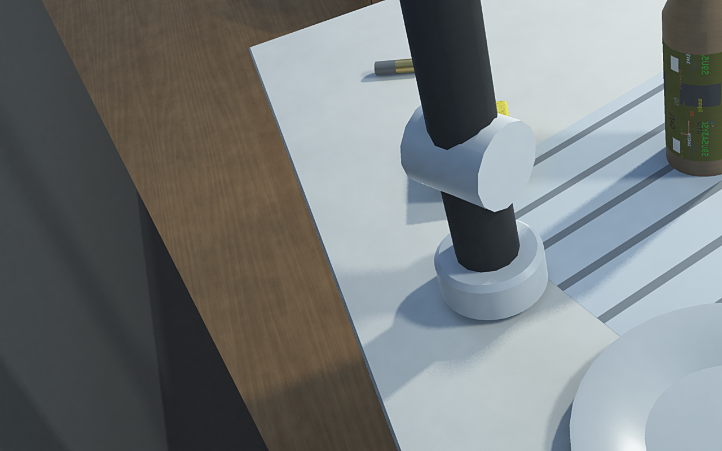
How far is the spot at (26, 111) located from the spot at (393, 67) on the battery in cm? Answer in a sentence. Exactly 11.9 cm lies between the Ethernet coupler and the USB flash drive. From the spot at (393, 67) on the battery to the spot at (26, 111) it is 35.7 cm.
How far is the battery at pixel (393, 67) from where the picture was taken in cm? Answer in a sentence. Along the camera's viewing axis, the battery at pixel (393, 67) is 92.6 cm out.
